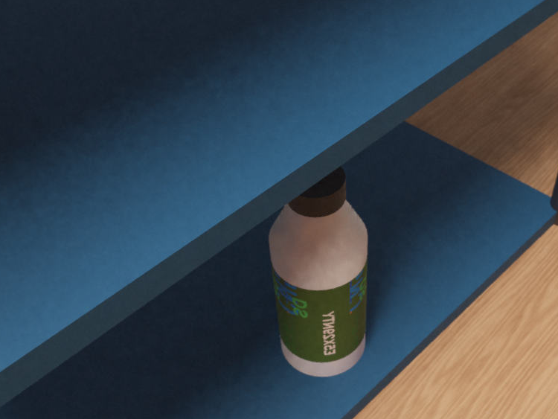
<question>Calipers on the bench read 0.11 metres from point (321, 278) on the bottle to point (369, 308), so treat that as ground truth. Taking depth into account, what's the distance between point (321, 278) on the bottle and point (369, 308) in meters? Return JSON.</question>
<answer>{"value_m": 0.11}</answer>
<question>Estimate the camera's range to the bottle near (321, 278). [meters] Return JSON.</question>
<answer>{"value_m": 0.38}</answer>
